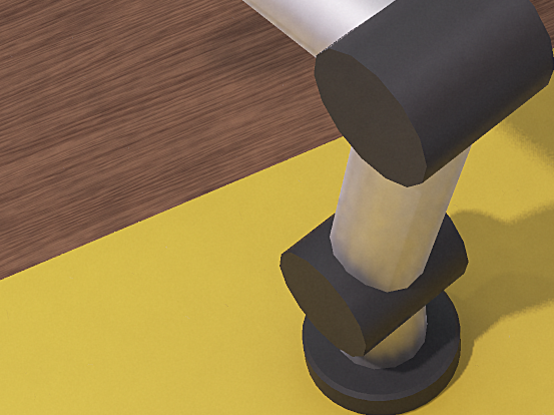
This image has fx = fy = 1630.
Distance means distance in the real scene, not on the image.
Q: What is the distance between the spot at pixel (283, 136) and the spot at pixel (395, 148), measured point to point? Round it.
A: About 151 centimetres
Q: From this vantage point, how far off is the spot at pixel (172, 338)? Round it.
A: About 152 centimetres
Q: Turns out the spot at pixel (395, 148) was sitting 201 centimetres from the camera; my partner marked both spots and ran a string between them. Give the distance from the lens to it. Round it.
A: 201 centimetres
